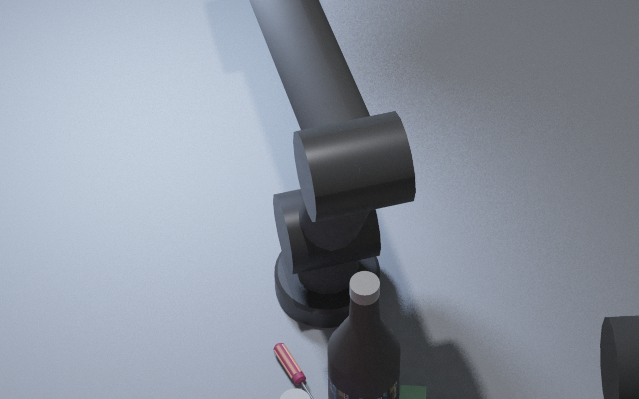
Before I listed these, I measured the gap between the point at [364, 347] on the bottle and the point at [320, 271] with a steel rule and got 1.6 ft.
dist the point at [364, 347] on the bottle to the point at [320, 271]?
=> 1.6 ft
